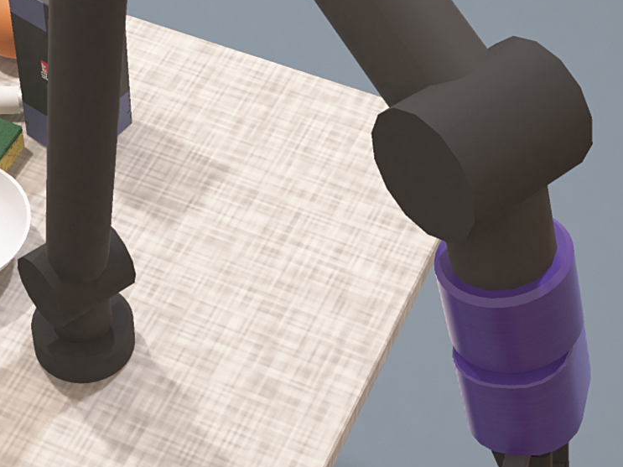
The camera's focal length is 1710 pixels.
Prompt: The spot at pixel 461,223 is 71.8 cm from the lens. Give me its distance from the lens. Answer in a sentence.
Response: I'll go with the given 71.8 cm.

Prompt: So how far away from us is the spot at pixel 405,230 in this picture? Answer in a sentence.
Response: The camera is 152.3 cm from the spot at pixel 405,230.

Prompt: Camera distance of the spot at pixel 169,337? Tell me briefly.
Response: Depth: 143.9 cm.

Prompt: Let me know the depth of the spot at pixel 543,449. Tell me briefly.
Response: Depth: 82.7 cm.

